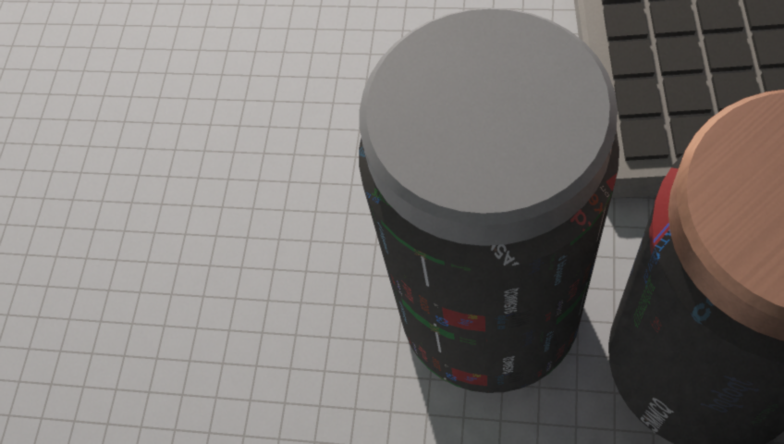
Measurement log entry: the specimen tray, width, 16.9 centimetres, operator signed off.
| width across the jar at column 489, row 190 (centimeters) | 6 |
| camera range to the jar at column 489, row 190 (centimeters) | 19.8 |
